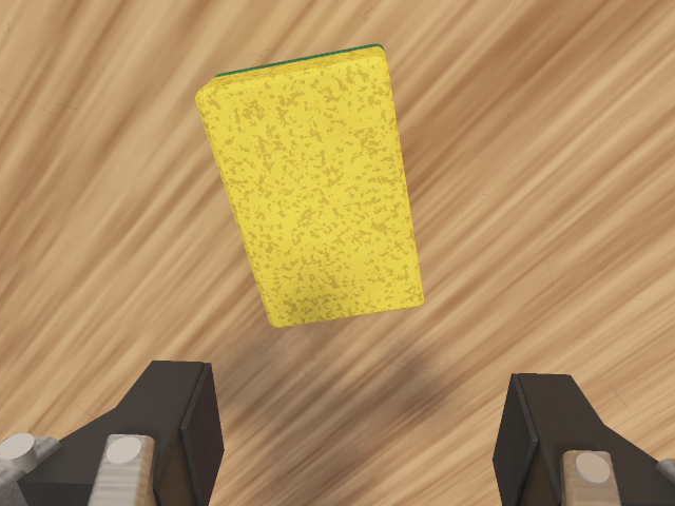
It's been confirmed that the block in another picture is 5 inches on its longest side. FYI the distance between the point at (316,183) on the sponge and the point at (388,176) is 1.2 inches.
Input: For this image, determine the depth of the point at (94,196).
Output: 10.8 inches.
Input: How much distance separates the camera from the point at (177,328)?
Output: 12.4 inches.
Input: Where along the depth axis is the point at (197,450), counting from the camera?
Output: 4.2 inches.
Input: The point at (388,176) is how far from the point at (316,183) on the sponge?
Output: 1.2 inches.
